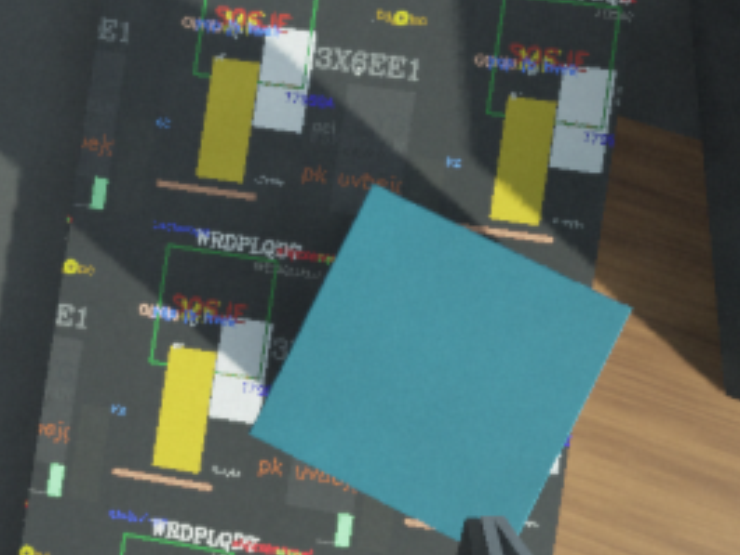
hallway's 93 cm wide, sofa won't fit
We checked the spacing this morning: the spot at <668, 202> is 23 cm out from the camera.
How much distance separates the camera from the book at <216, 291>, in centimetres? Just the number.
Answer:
21.5
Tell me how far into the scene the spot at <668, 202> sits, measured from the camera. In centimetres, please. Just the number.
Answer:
23
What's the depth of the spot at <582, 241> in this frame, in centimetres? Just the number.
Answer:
21.8
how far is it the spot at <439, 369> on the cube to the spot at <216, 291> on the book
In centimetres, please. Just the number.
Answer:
7
